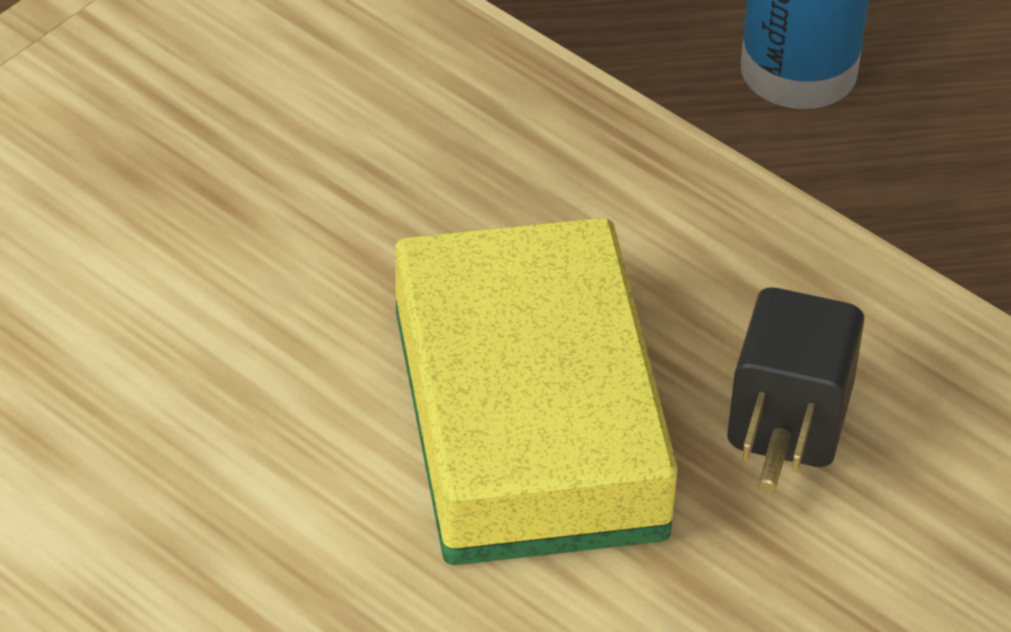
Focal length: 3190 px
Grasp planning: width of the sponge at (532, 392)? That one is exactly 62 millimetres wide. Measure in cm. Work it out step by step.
True size = 6.2 cm, as given
There's nothing to calculate: the width is 6.2 cm.
